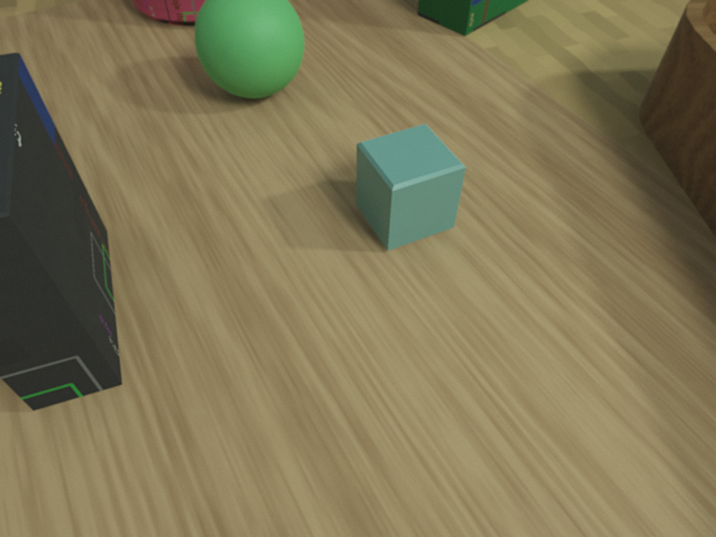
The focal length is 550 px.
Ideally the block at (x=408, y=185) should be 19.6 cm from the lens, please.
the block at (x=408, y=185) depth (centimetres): 20.7
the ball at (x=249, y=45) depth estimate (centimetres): 26.4
